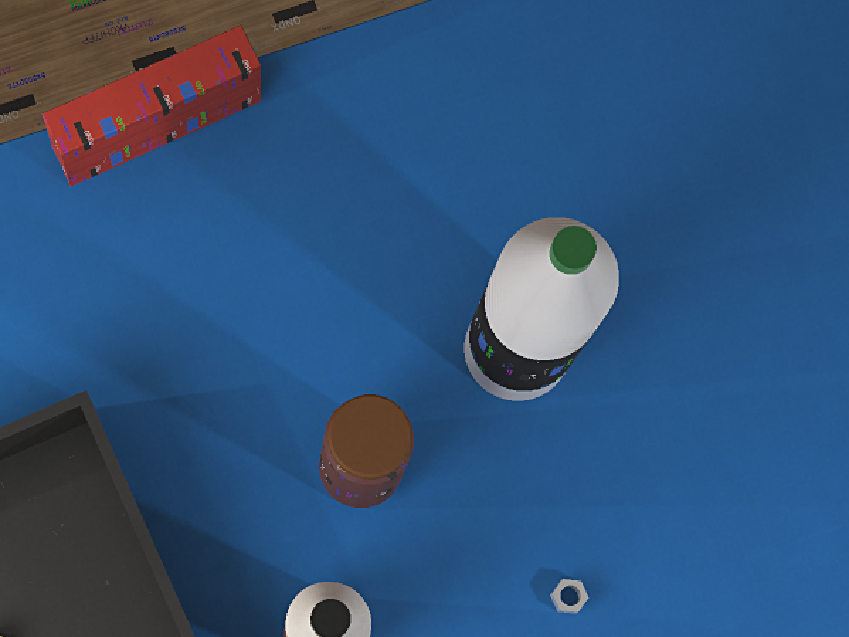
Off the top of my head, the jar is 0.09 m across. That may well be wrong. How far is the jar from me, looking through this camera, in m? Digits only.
1.54
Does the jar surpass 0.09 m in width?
No.
